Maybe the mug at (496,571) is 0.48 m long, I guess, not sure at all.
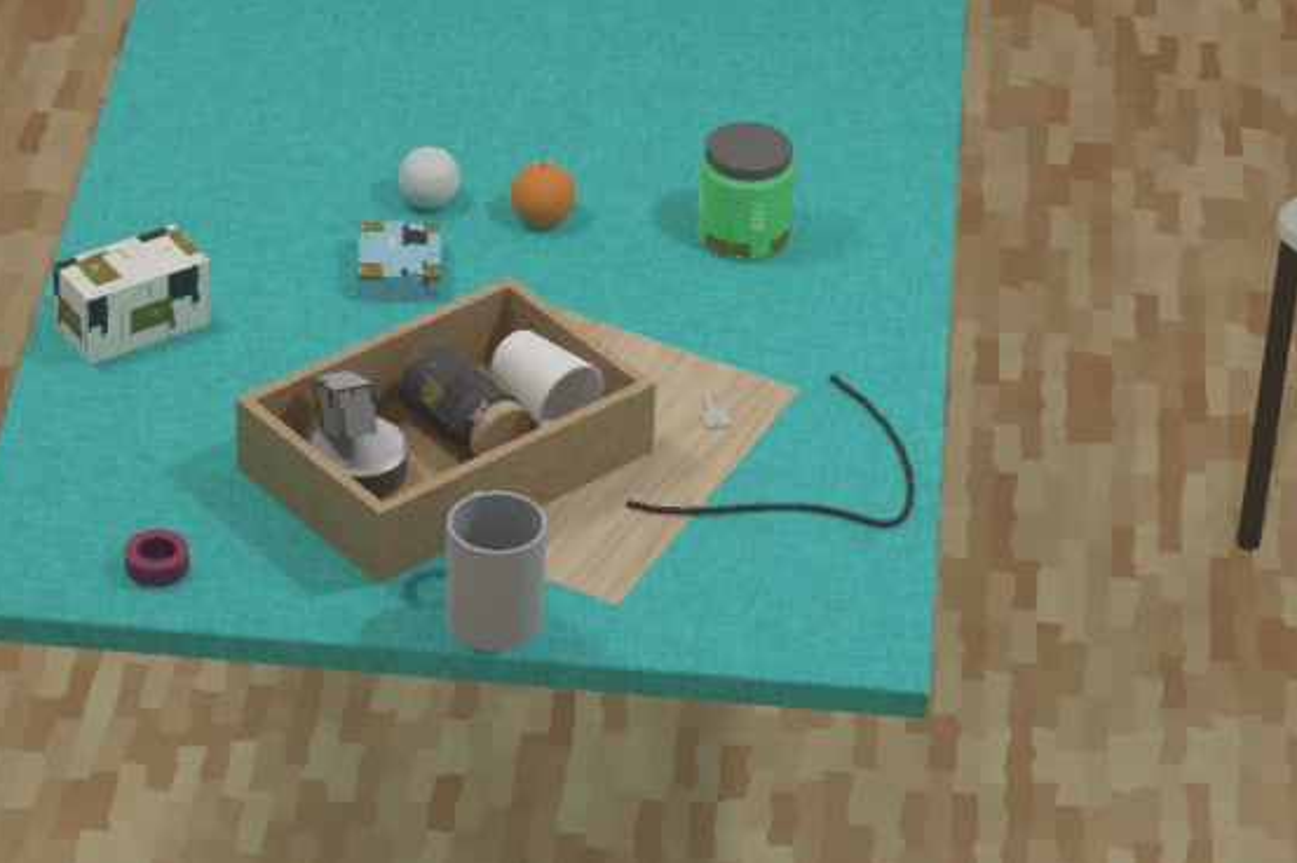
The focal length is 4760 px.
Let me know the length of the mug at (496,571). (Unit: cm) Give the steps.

Depth ~ 391.3 cm
Endpoints: (496, 493), (496, 650)
Span in pixels = 650 - 493 = 157 px
Real span = depth * span in pixels / focal length = 391.3 * 157 / 4760 = 12.9 cm
